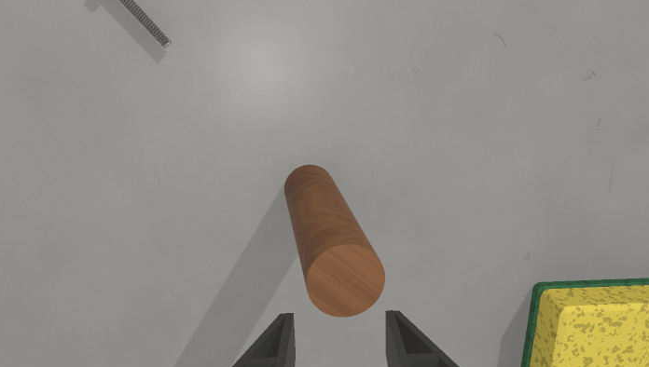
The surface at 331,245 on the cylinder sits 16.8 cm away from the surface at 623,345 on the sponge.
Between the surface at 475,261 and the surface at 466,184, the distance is 3.7 cm.
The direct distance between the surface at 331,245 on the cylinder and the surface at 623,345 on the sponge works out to 16.8 cm.
